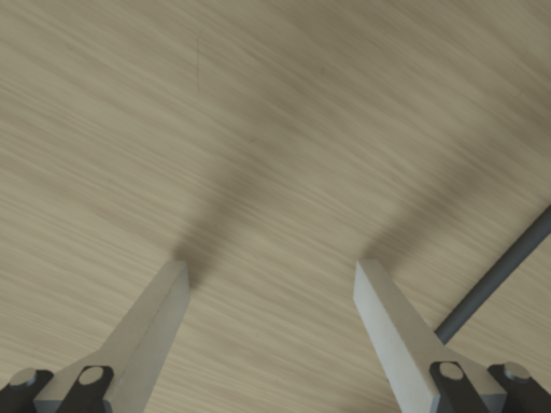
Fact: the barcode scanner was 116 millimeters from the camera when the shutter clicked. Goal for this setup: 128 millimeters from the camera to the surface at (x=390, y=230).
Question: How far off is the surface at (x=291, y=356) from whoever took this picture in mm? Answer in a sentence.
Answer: That's 142 millimeters.

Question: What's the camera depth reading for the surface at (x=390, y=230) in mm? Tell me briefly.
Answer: Close to 120 millimeters.

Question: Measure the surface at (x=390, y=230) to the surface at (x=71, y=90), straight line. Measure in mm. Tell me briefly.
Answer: About 128 millimeters, straight-line.

